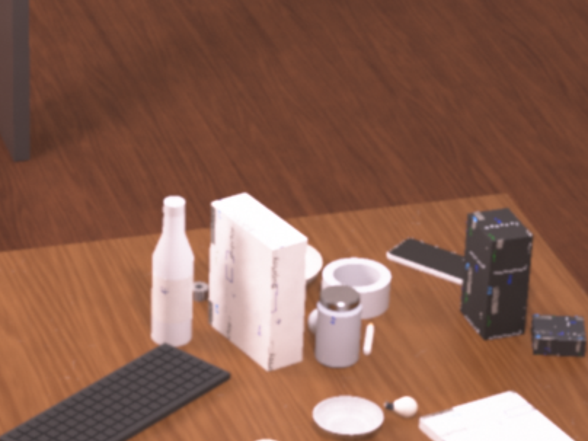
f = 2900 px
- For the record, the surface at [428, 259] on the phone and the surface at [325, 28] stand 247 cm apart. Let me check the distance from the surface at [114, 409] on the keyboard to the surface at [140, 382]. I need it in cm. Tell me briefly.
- Straight line: 8 cm.
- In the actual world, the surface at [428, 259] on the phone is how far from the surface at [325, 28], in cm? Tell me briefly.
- Straight line: 247 cm.
